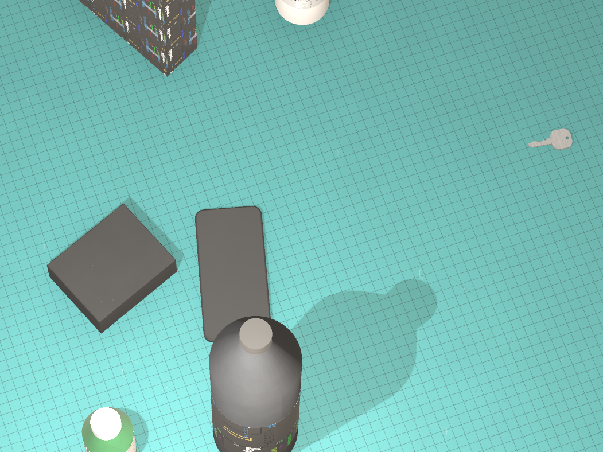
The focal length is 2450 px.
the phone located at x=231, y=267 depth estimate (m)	2.59
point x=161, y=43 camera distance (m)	2.6
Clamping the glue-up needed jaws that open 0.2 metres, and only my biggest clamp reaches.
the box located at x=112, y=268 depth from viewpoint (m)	2.55
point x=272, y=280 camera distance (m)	2.59
